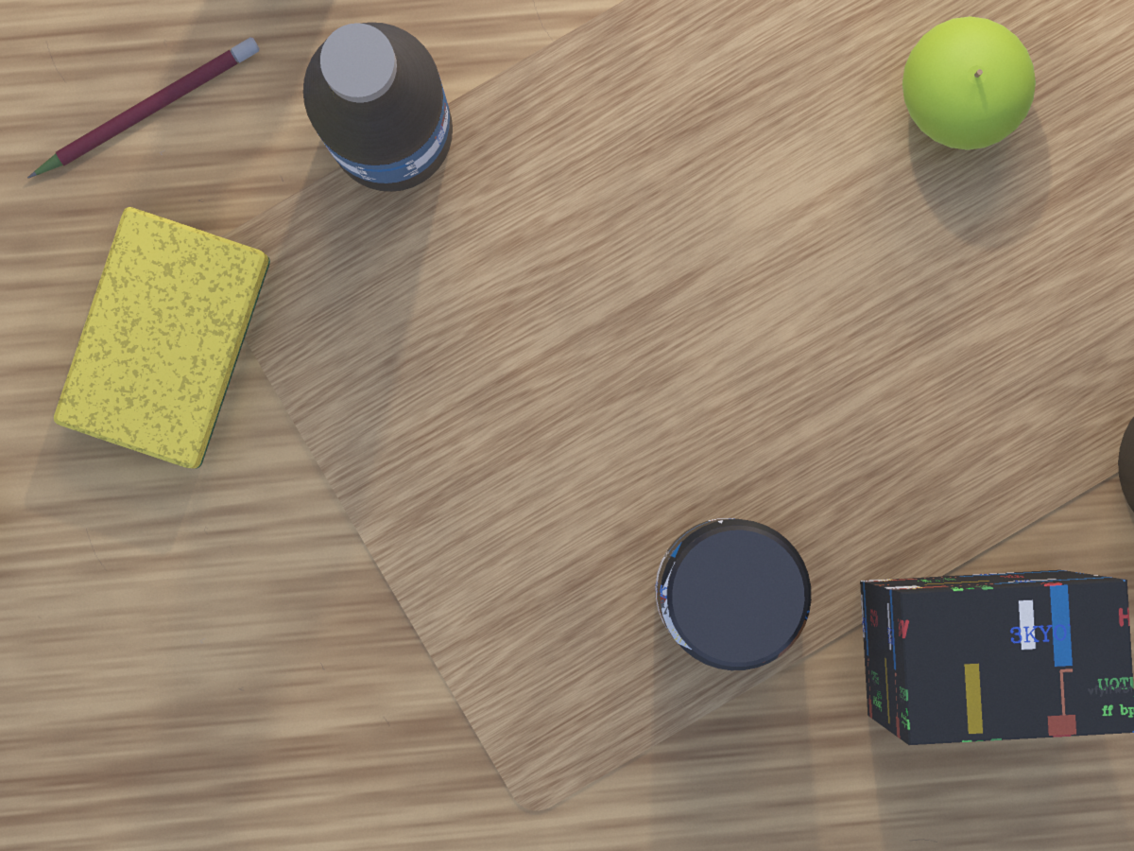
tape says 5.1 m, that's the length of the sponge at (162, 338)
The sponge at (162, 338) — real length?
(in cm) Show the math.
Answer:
5.1 m can't be right, so I'll go by the picture.
Distance ~ 142.8 cm
Endpoints: (125, 446), (199, 229)
Apparent size = sqrt((199 - 125)**2 + (446 - 229)**2) = 229 px
Focal length ~ 3050 px
Physical size = distance * apparent size / focal length = 142.8 * 229 / 3050 = 10.7 cm
